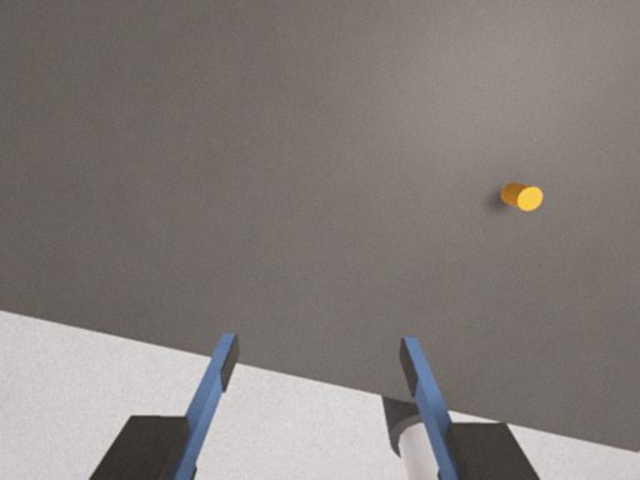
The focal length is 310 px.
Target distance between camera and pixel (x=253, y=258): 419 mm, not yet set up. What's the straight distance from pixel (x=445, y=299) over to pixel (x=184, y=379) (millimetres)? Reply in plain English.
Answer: About 1296 mm.
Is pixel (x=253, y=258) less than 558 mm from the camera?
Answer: Yes
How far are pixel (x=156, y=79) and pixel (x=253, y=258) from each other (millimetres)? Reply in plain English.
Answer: 204 mm
